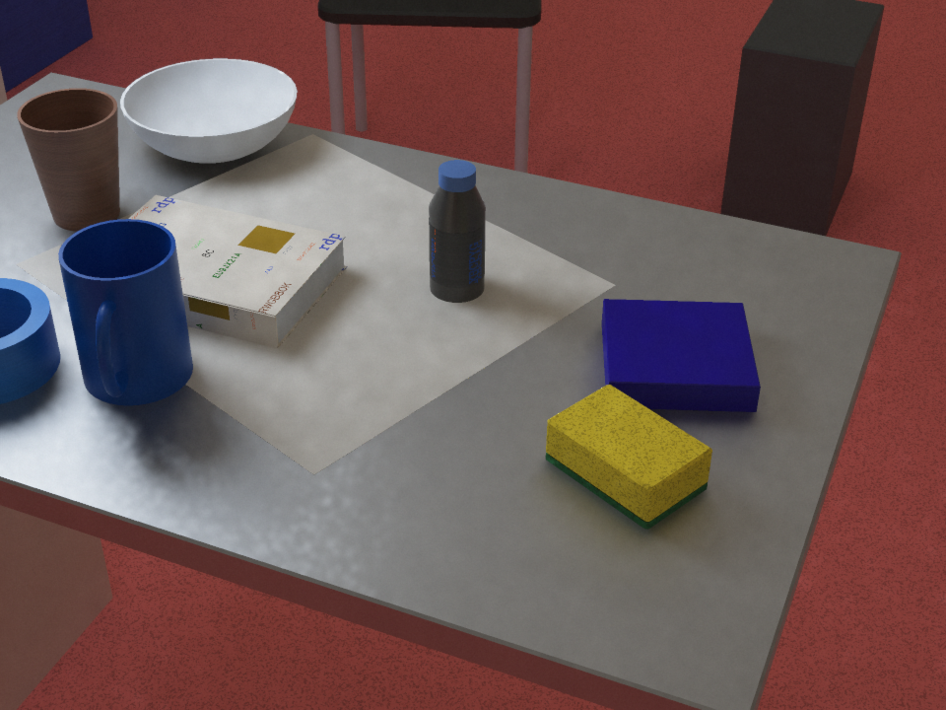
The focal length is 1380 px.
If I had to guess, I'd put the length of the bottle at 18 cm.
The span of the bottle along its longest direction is 12 cm.
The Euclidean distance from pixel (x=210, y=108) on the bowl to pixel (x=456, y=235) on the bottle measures 42.1 cm.
